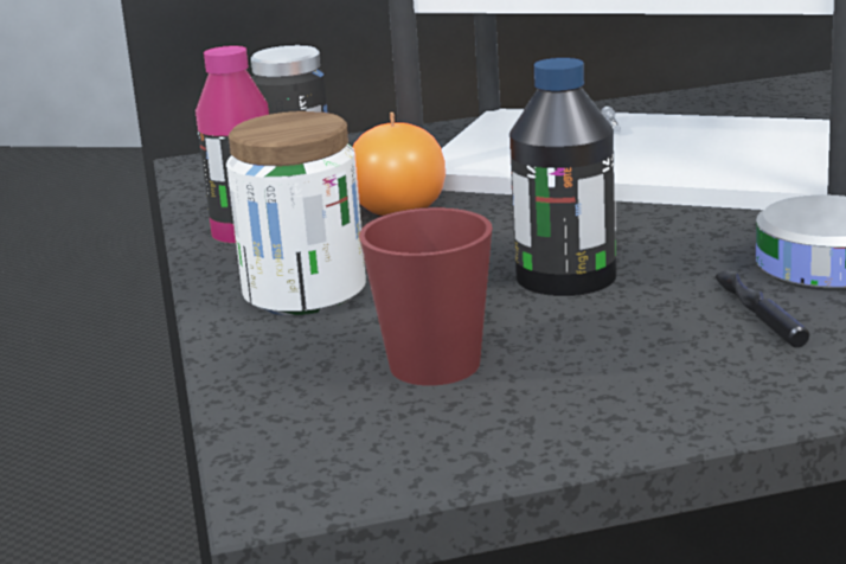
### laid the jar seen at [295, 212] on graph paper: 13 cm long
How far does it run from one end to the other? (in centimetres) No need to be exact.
13

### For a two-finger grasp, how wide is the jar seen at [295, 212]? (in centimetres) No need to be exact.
8

